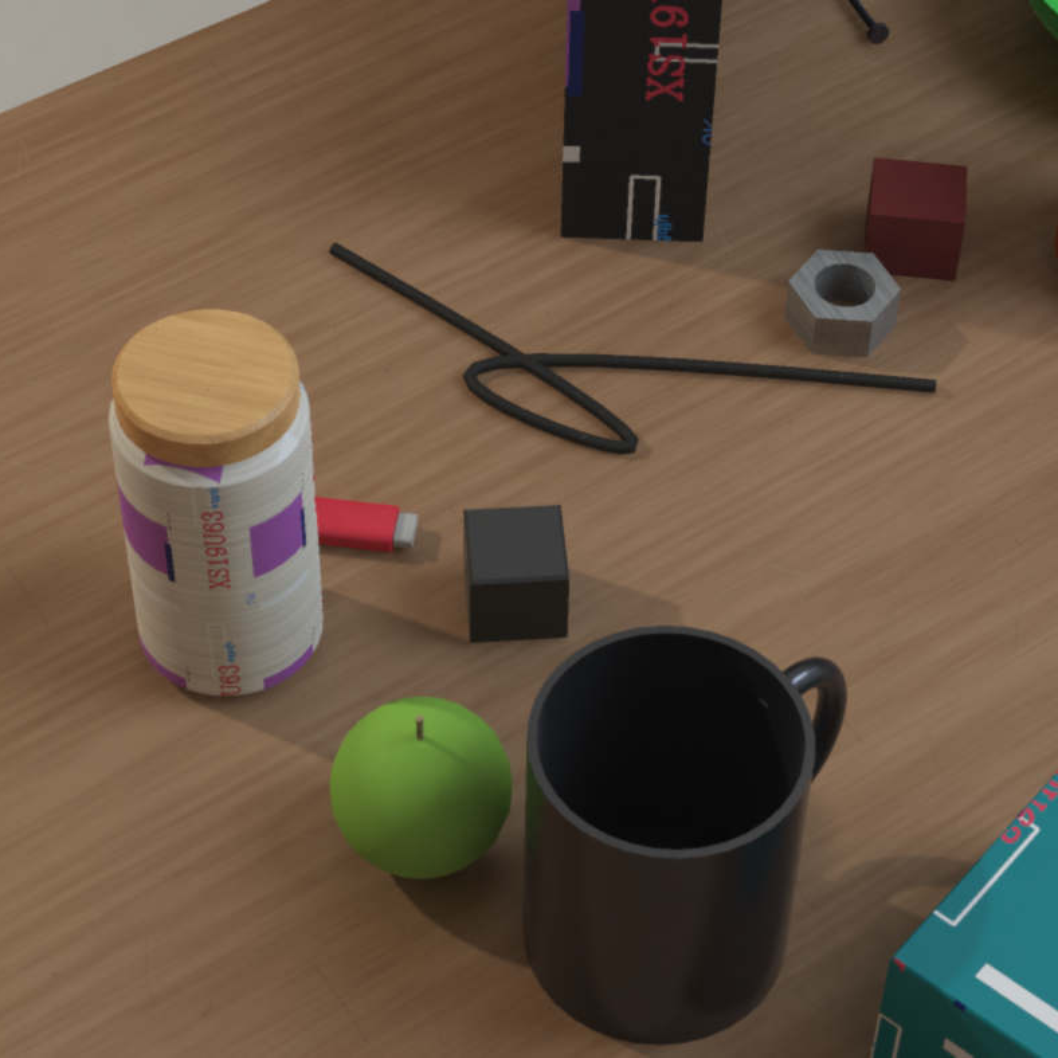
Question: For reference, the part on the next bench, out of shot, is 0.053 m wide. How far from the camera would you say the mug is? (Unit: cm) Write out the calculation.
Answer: Physical size ≈ 8.8 cm
Edges: (525, 800), (798, 868)
Apparent size = sqrt((798 - 525)^2 + (868 - 800)^2) = 281 px
Focal length ≈ 2890 px
Distance from the camera = focal length * physical size / apparent size = 2890 * 8.8 / 281 = 90.5 cm
